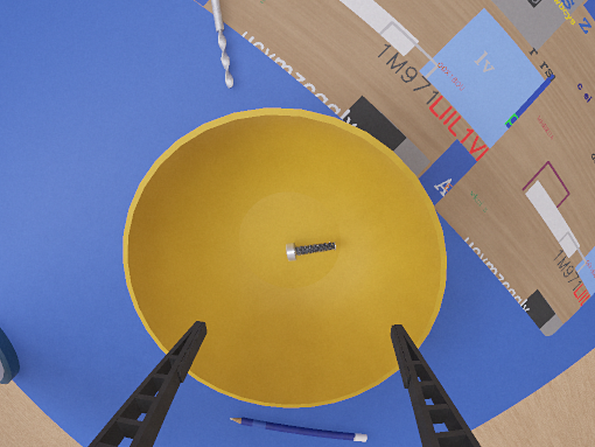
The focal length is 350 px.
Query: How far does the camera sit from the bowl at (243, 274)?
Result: ~0.232 m
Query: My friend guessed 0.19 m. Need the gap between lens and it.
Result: ~0.232 m
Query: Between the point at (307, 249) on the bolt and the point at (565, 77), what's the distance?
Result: ~0.213 m
